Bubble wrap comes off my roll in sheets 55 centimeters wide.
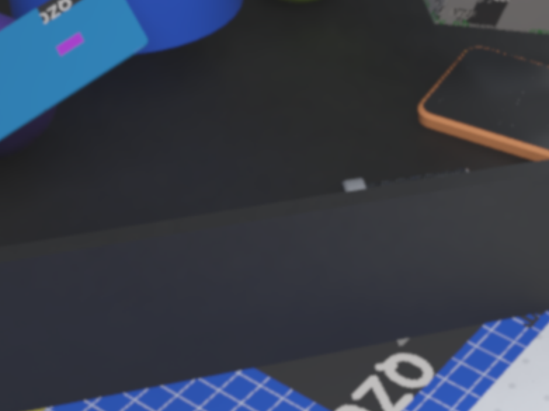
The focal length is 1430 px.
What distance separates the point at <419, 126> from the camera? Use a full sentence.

The distance between the lens and the point at <419, 126> is 68 centimeters.

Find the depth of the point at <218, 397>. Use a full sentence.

Seen from the camera, the point at <218, 397> lies at a depth of 55.9 centimeters.

